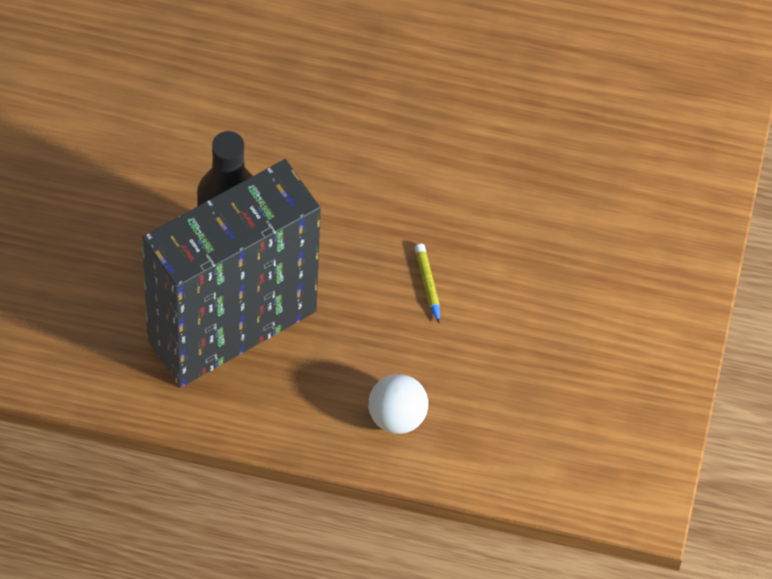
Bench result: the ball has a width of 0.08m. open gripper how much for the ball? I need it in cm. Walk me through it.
Actual span ≈ 8.0 cm (from the question)
No estimate is needed, so the answer is 8.0 cm.
